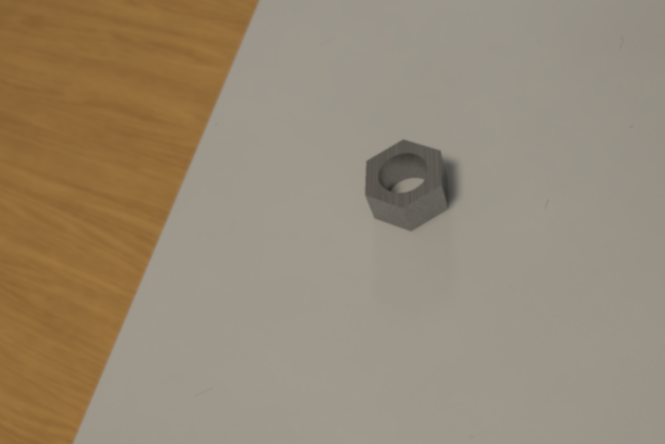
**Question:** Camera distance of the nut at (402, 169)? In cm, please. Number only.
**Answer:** 22.7

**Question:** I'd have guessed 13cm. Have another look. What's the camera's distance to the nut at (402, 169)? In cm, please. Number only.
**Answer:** 22.7

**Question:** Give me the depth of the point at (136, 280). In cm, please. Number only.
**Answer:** 60.4

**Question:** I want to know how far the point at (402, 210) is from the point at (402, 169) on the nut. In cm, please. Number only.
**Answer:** 1.8

